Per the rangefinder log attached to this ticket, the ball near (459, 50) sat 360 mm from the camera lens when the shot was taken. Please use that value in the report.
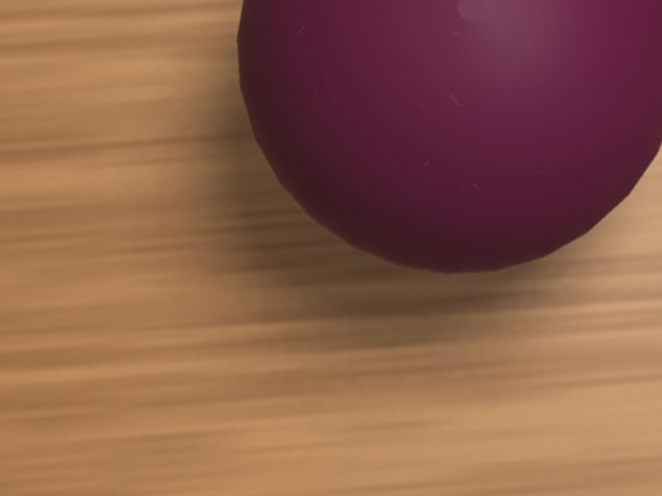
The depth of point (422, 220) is 376 mm.
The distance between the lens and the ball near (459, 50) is 360 mm.
